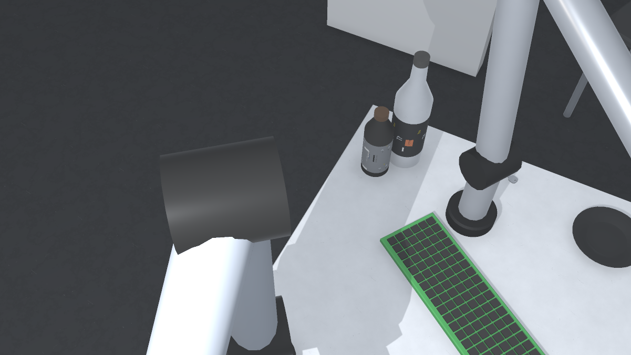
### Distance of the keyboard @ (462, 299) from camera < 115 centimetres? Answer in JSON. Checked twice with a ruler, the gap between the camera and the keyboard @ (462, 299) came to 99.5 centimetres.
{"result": true}

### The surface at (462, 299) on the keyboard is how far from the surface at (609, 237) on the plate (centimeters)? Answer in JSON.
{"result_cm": 28.8}

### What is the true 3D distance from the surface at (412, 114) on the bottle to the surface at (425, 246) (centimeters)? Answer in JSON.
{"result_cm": 21.6}

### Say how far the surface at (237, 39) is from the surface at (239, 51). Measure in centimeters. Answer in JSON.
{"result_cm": 6.2}

